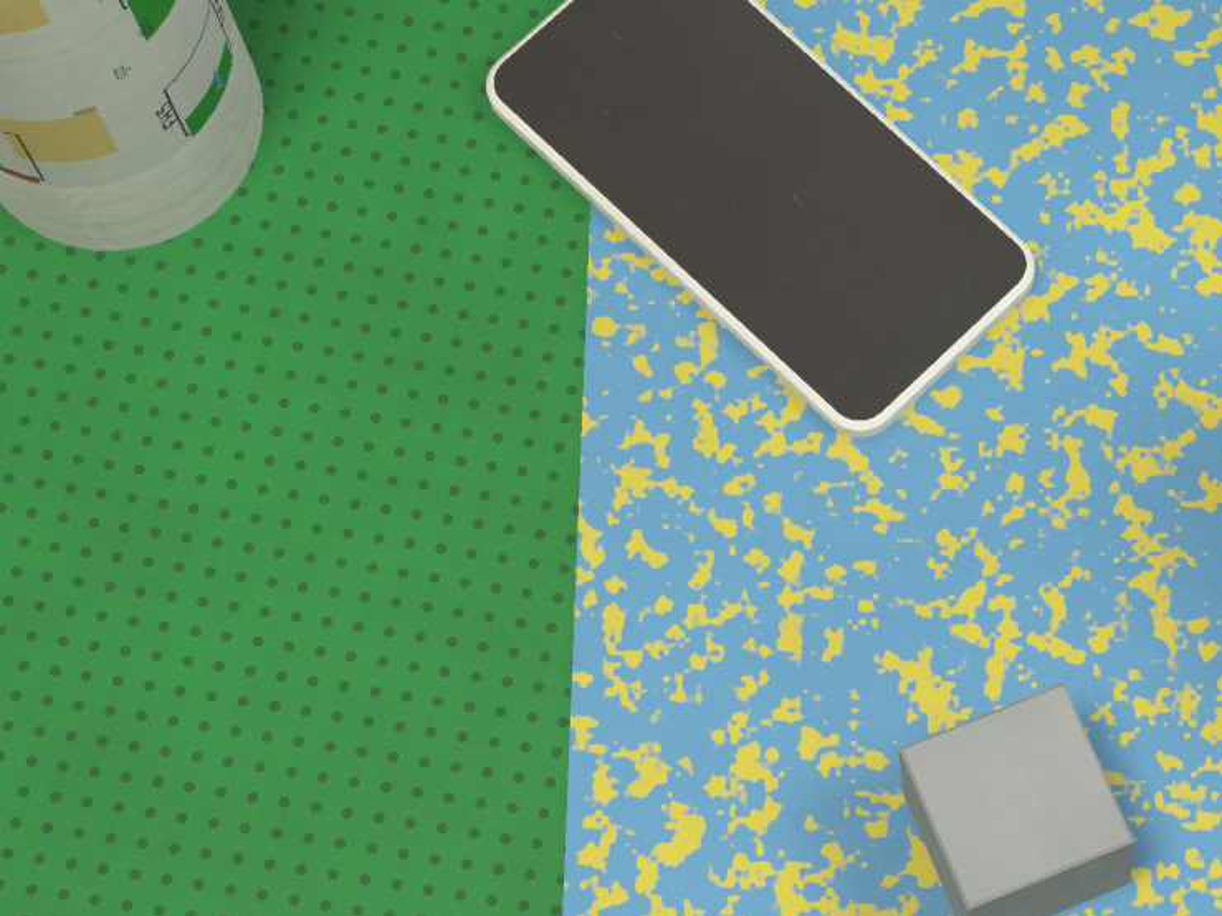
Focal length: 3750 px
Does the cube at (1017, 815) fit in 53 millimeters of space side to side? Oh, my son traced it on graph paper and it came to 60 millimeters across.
no
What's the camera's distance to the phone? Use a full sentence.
The distance from the camera to the phone is 1291 millimeters.
